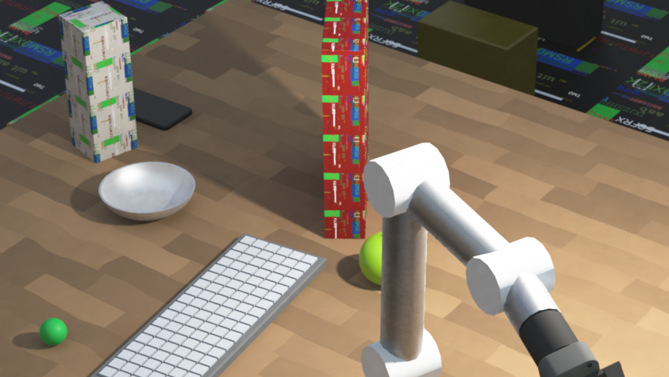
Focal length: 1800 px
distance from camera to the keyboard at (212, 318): 2.27 metres.
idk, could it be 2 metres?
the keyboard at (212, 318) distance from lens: 2.27 metres.
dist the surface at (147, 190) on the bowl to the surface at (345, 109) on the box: 0.37 metres.
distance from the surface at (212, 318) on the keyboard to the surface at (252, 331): 0.06 metres.
